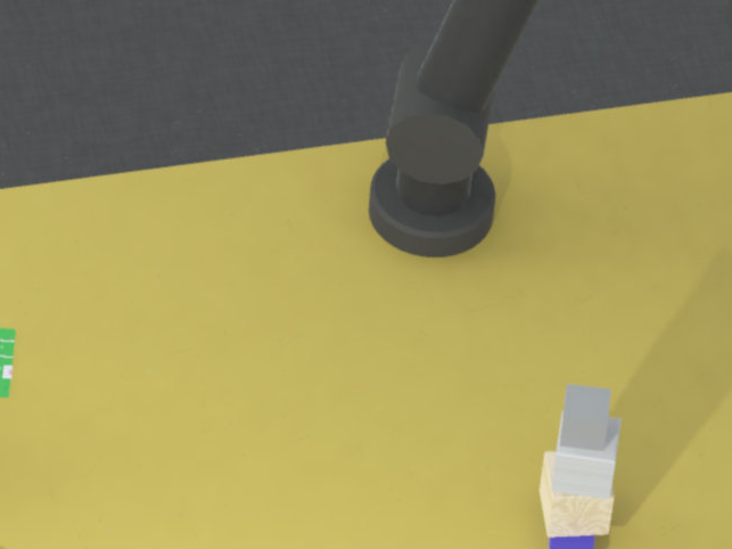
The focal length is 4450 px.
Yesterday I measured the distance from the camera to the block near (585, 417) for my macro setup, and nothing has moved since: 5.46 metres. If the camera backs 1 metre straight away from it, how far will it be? 6.46 metres
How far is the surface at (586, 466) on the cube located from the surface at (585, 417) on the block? ~0.07 metres
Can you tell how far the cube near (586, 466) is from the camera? ~5.5 metres
